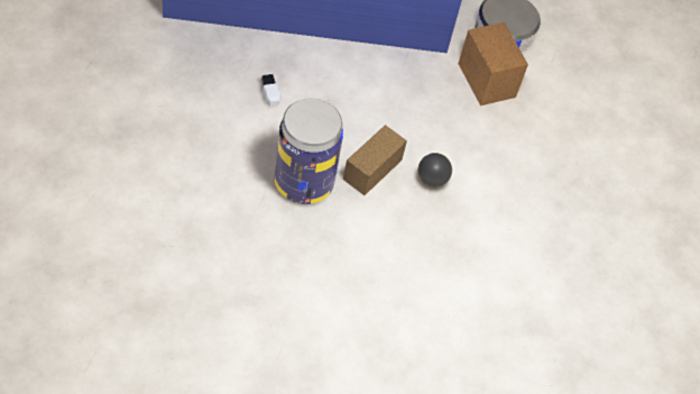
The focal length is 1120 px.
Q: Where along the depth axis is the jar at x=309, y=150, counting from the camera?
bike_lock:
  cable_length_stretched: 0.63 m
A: 1.26 m.
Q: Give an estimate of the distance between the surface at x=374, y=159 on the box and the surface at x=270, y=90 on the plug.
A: 0.17 m.
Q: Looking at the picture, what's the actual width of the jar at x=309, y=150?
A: 0.07 m.
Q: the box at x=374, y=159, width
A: 0.05 m.
